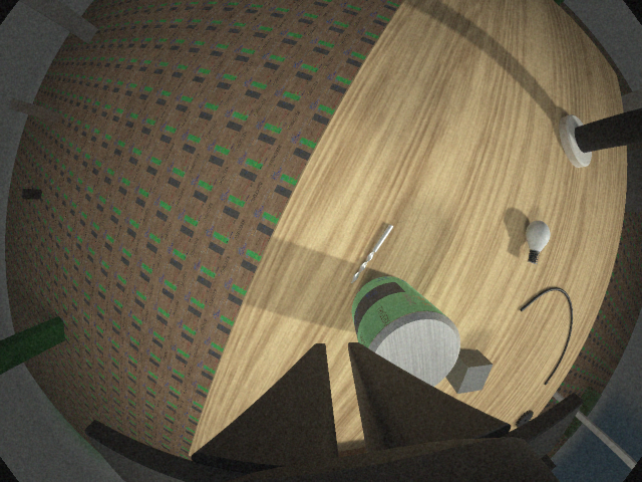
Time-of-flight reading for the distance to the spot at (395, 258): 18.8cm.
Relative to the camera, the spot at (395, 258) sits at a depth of 18.8cm.
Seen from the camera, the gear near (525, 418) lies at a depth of 19.7cm.
